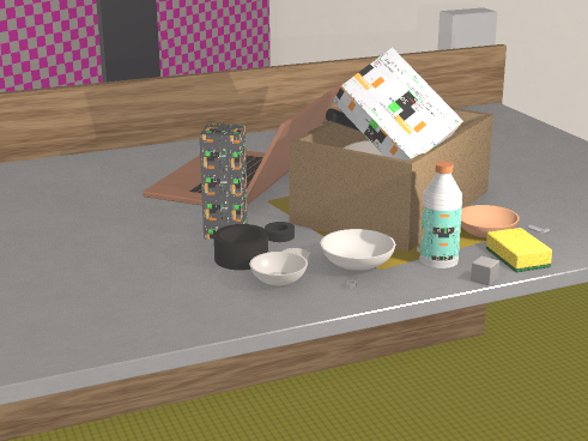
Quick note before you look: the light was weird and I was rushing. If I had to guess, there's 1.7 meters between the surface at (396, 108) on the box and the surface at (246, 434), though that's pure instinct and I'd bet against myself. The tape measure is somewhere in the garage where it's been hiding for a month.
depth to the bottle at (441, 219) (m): 1.7
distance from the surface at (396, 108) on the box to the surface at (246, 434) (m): 1.11
